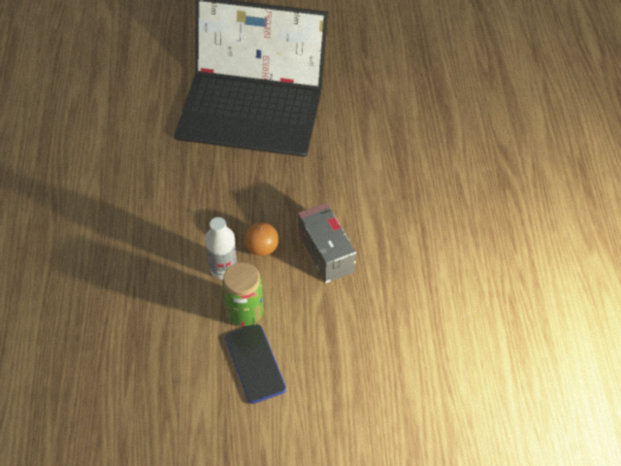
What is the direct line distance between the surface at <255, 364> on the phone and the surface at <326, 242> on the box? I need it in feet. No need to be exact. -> 1 foot
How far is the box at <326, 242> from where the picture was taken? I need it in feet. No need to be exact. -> 6 feet
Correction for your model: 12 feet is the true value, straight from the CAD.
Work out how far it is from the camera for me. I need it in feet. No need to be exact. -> 12 feet
